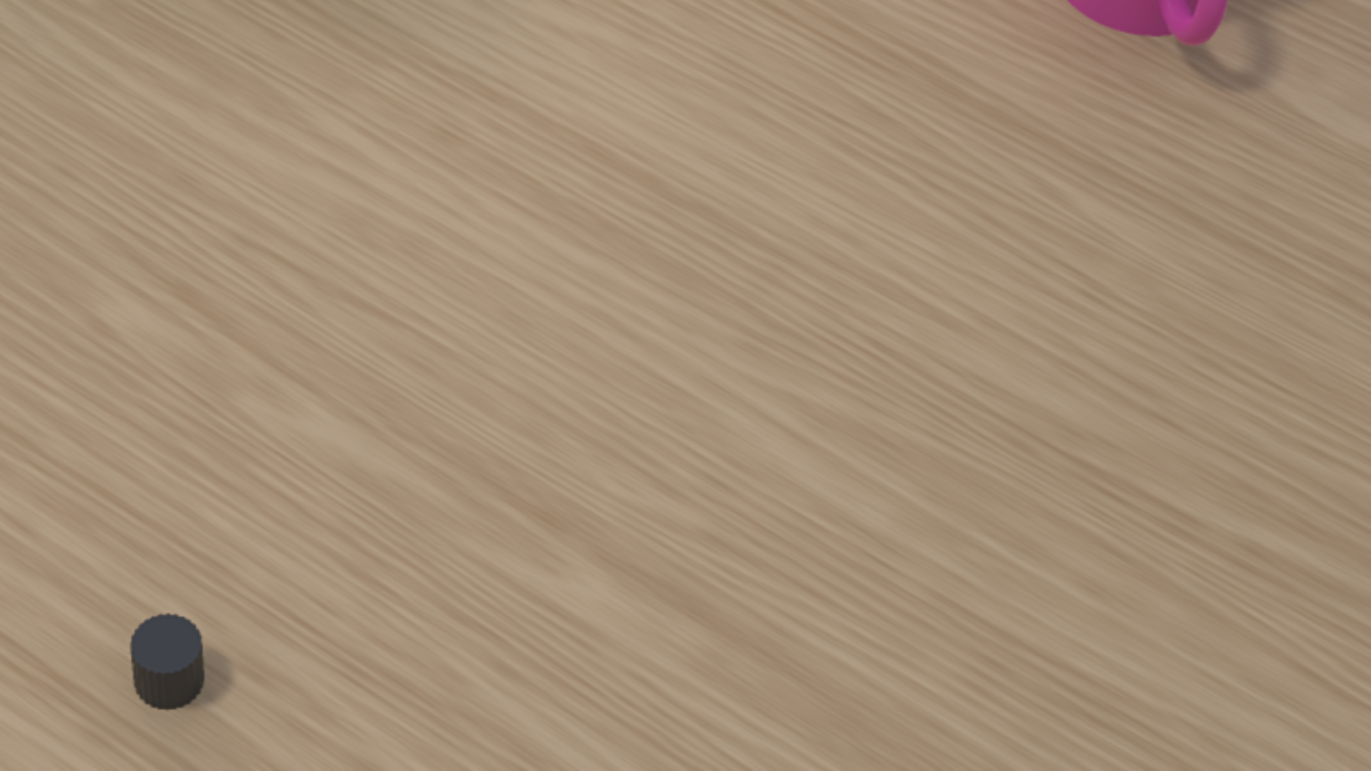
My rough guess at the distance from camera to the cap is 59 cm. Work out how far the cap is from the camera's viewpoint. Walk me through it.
Actual size ~ 2.0 cm
Endpoints: (131, 663), (202, 659)
Apparent size = sqrt((202 - 131)**2 + (663 - 659)**2) = 71 px
Focal length ~ 2650 px
Distance = focal length * actual size / apparent size = 2650 * 2.0 / 71 = 74.6 cm
